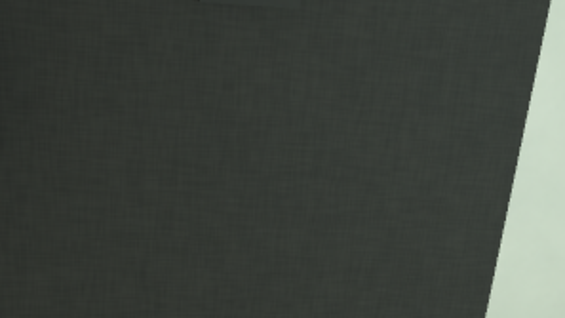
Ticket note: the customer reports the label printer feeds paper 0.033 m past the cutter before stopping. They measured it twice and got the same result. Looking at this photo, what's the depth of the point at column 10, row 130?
~0.363 m
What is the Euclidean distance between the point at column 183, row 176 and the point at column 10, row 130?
~0.095 m
